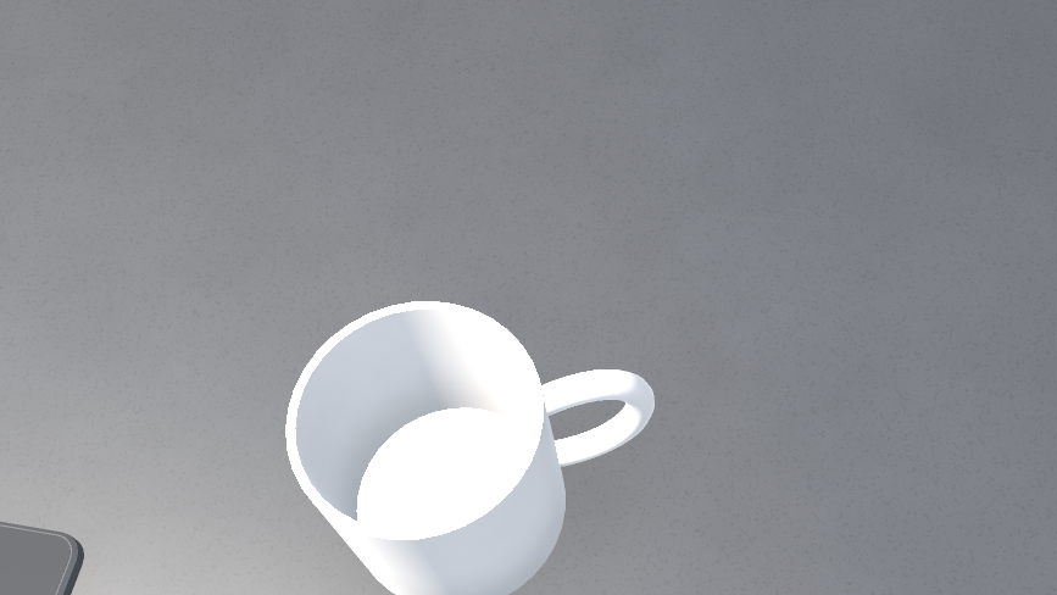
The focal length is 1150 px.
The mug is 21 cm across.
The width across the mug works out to 21 cm.
